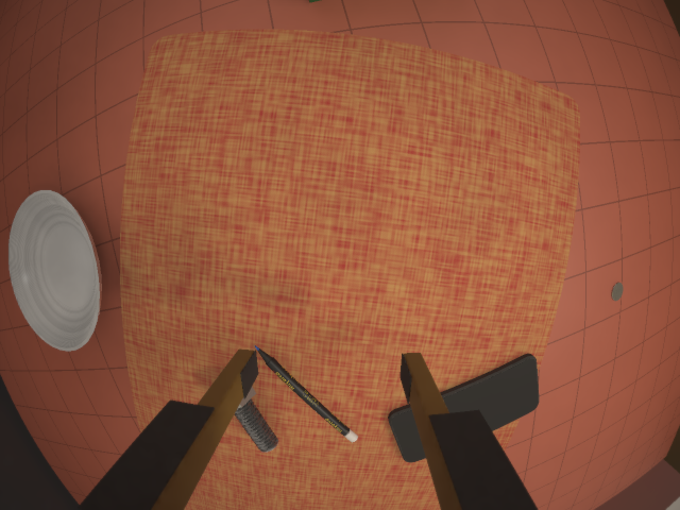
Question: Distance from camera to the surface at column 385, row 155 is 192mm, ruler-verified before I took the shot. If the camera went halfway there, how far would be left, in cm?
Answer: 9.6 cm

